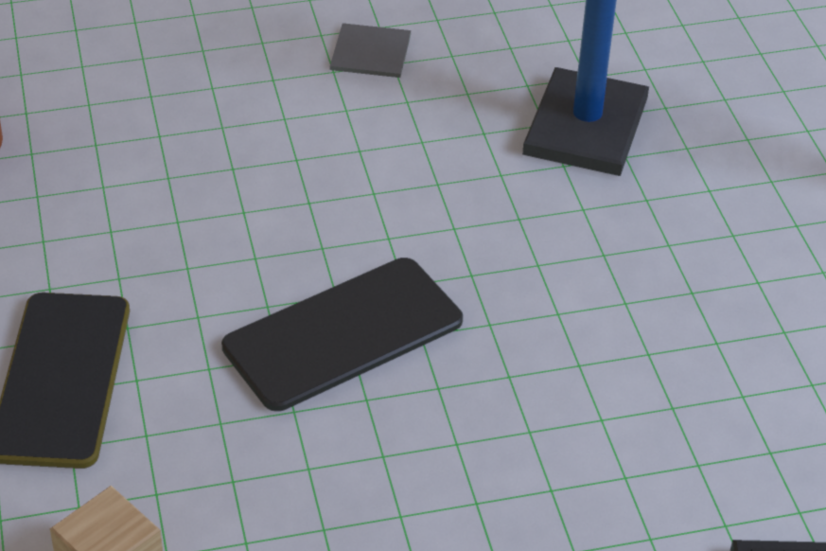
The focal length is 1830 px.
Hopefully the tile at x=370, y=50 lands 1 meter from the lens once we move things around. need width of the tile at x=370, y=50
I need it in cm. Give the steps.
Depth ≈ 143.8 cm
Edge pixels: (335, 46), (405, 54)
Span in pixels = √((405 − 335)² + (54 − 46)²) = 70 px
Real span = depth × span in pixels / focal length = 143.8 × 70 / 1830 = 5.5 cm
